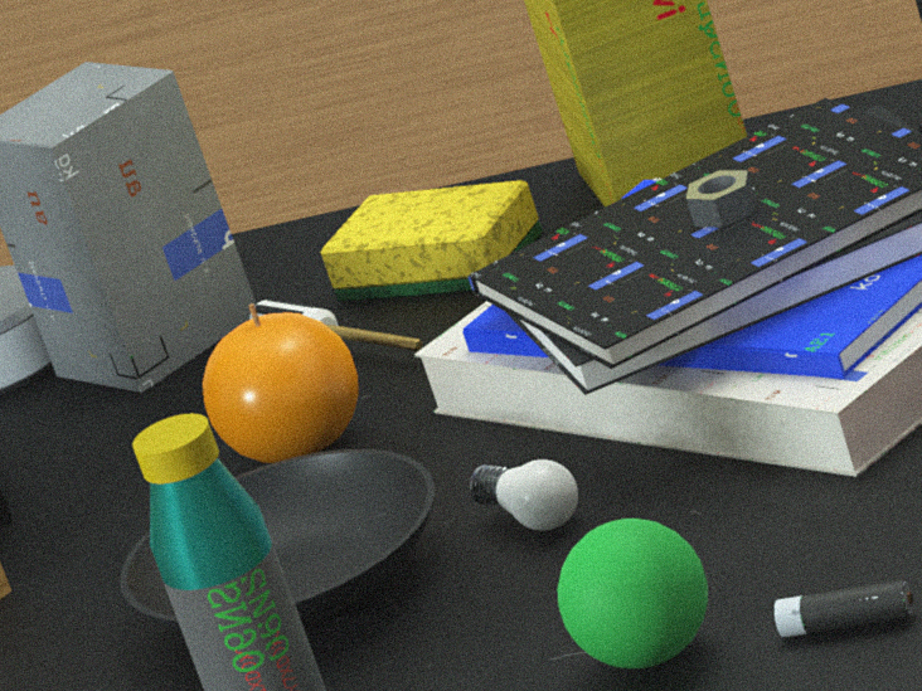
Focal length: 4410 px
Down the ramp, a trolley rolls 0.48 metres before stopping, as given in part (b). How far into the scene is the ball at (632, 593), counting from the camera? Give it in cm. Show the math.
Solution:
Real span ≈ 5.6 cm
Edges: (558, 593), (707, 593)
Span in the image = 707 − 558 = 149 px
Depth = focal length × real span ÷ span in the image = 4410 × 5.6 ÷ 149 = 165.7 cm
